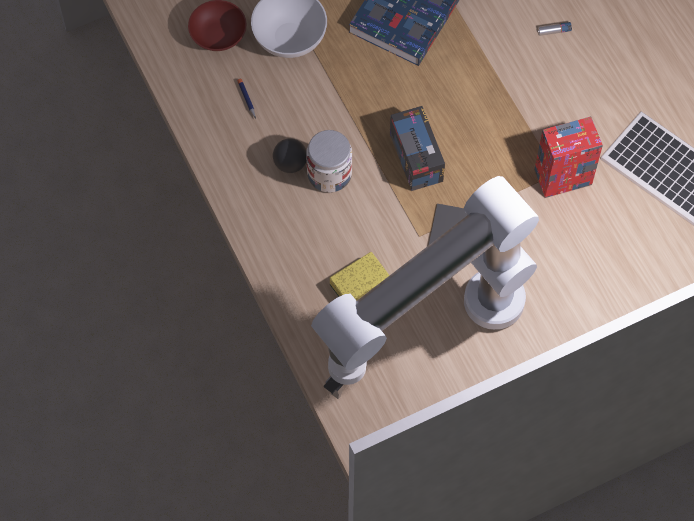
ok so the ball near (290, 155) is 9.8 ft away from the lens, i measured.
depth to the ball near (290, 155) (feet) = 9.8
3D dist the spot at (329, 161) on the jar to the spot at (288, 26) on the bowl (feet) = 1
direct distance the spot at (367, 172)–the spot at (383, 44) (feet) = 0.8
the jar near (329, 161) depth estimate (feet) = 9.7
